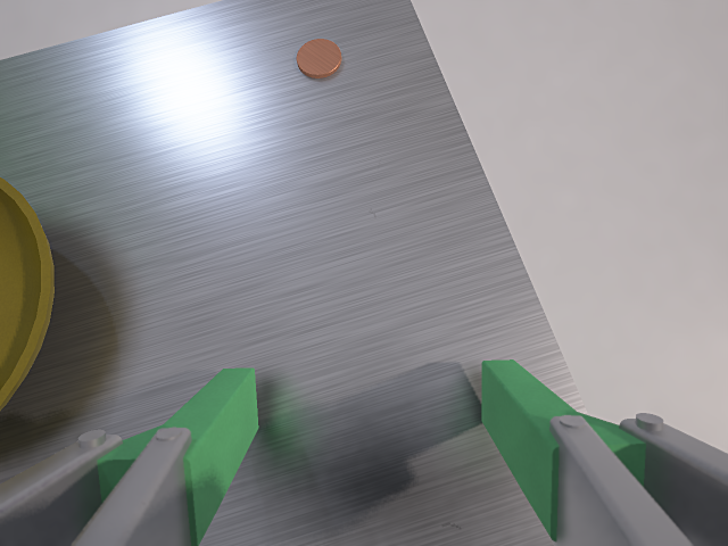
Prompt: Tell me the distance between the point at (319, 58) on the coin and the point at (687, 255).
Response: Somewhere around 15.9 centimetres.

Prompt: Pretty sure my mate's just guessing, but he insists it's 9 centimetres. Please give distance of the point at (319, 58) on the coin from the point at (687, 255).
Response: About 15.9 centimetres apart.

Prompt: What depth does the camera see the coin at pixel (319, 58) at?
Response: Approximately 18 centimetres.

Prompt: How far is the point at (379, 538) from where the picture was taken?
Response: Somewhere near 13 centimetres.

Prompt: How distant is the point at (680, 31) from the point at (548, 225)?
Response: About 10.7 centimetres.

